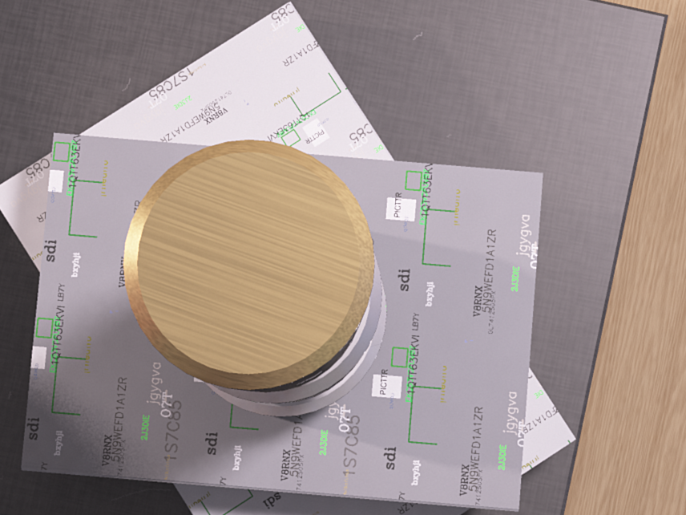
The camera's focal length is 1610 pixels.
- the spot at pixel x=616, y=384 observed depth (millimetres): 1431
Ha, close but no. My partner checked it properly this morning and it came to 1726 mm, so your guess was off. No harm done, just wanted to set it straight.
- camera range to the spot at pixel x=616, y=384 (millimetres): 1726
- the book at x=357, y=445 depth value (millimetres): 823
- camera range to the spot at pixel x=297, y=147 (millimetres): 869
